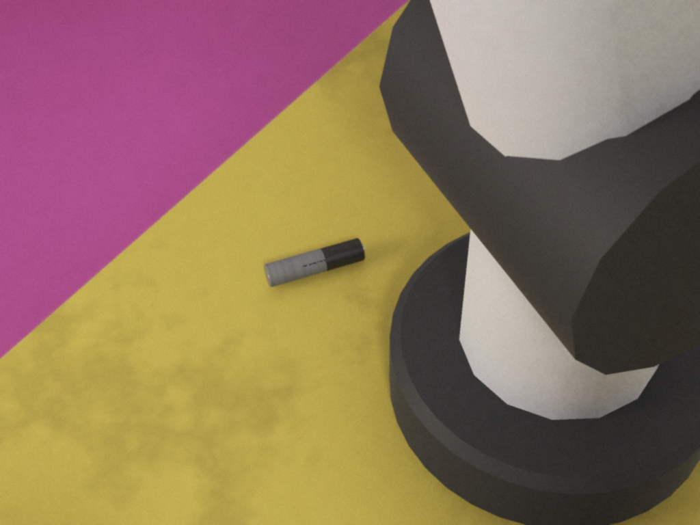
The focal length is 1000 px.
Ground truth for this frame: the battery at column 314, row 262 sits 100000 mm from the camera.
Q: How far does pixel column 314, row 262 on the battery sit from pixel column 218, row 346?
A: 56 mm
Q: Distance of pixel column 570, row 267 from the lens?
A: 250 mm
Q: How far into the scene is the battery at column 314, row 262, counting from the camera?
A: It looks closer to 434 mm, so I'd double-check that 100000 mm.
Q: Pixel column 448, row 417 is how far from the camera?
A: 352 mm
